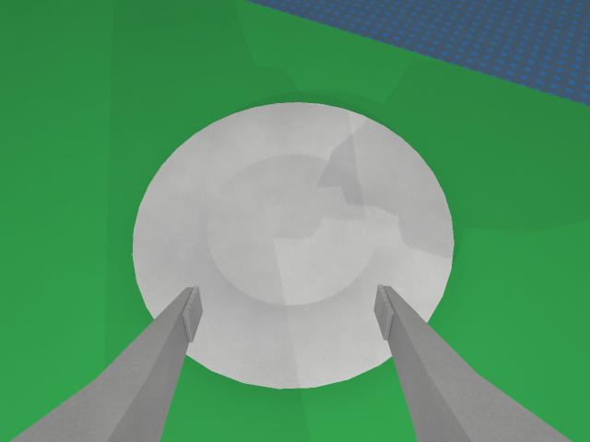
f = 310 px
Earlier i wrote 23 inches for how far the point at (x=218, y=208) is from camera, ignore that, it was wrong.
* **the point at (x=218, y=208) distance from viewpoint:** 8.1 inches
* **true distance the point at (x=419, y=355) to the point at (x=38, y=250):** 9 inches
